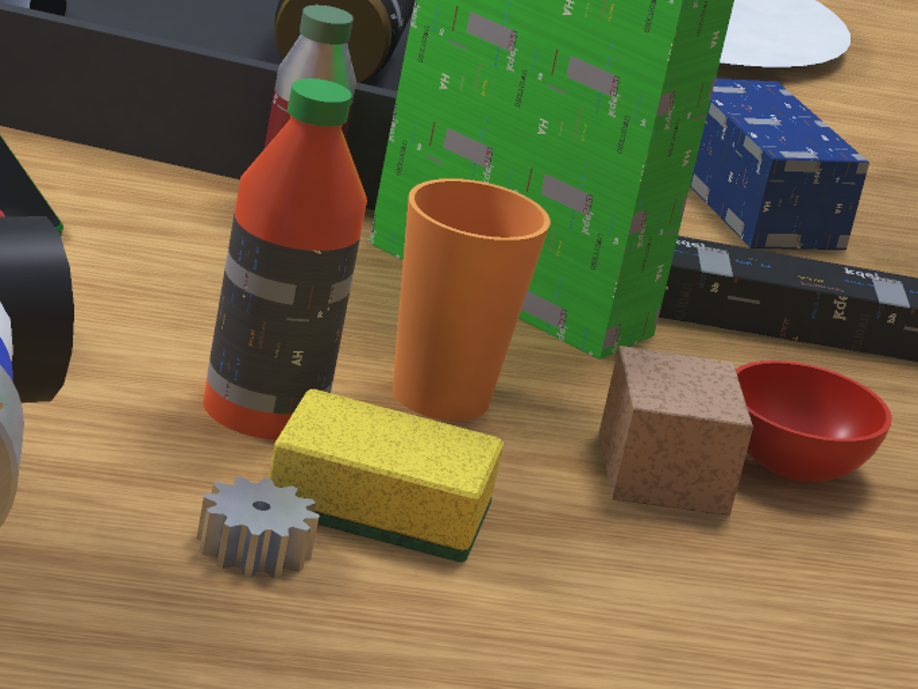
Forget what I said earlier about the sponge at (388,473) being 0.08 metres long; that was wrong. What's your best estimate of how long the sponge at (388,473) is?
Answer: 0.11 metres
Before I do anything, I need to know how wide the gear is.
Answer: 0.05 metres
